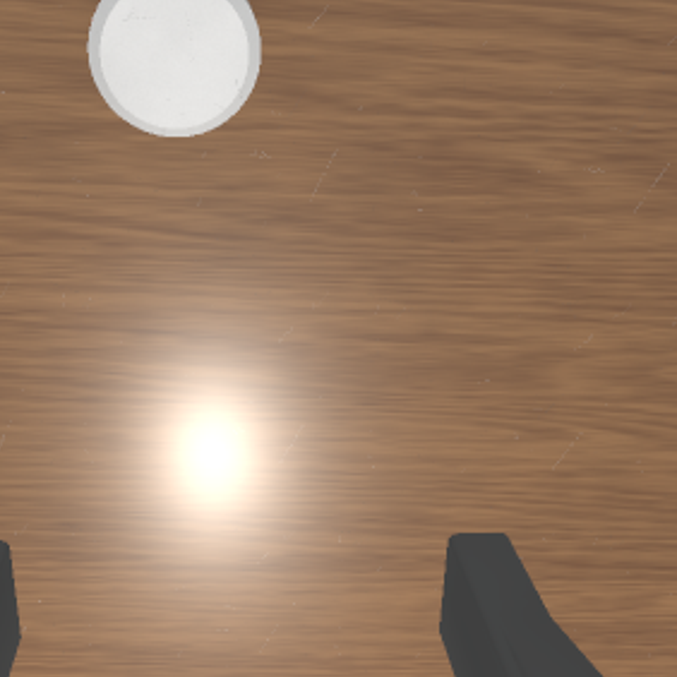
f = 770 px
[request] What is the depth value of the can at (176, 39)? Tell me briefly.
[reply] Looks like 21.8cm.
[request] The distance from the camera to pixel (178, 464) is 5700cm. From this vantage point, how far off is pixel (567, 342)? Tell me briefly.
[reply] The camera is 47cm from pixel (567, 342).
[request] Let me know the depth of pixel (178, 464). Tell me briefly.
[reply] Roughly 47.3cm. The 5700cm figure must have the wrong number or unit.
